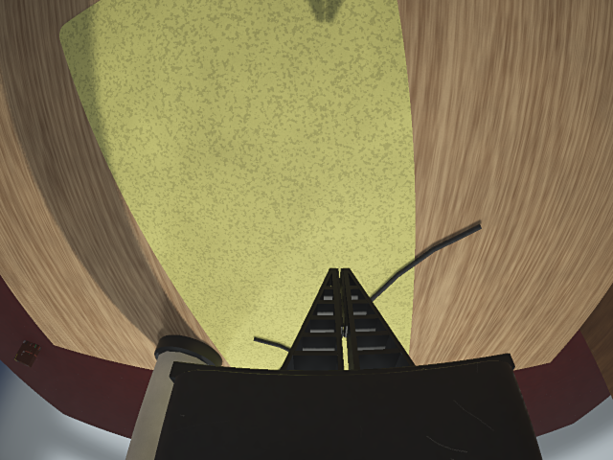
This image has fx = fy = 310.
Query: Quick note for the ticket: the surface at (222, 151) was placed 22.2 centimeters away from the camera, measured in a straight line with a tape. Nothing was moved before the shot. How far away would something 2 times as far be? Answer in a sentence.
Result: That comes to 44.4 centimeters.
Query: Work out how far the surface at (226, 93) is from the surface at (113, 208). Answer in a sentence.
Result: In the real scene, the surface at (226, 93) and the surface at (113, 208) are separated by 15.9 centimeters, point to point.
